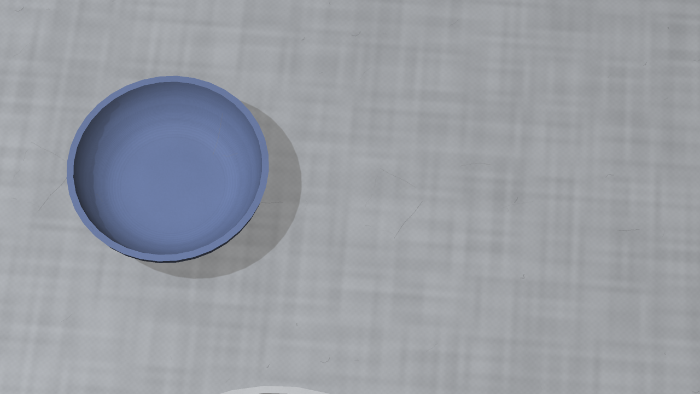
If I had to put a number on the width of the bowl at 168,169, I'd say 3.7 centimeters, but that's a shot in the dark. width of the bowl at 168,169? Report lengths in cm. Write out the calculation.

Depth: about 71.7 cm
Edge pixels: (66, 169), (268, 169)
Apparent size = 268 - 66 = 202 px
Focal length: about 1620 px
Real size = depth * apparent size / focal length = 71.7 * 202 / 1620 = 8.9 cm
